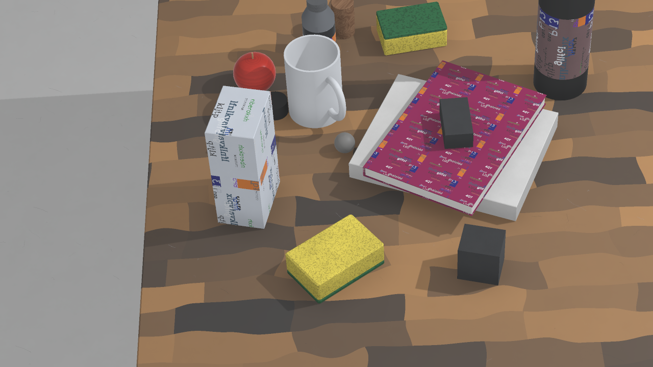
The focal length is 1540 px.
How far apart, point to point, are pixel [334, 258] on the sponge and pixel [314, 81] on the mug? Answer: I get 28 cm.
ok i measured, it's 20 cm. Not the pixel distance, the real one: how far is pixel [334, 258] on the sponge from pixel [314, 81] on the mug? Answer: 20 cm, going by the figure you gave.
